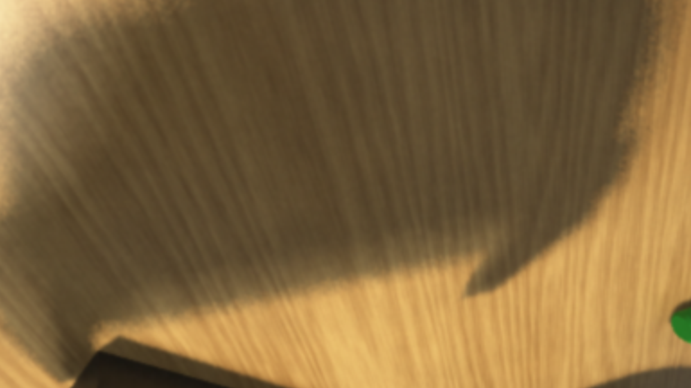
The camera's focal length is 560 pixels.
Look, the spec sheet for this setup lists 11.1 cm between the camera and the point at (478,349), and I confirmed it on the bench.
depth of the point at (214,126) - 6.7 cm.
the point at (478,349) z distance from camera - 11.1 cm.
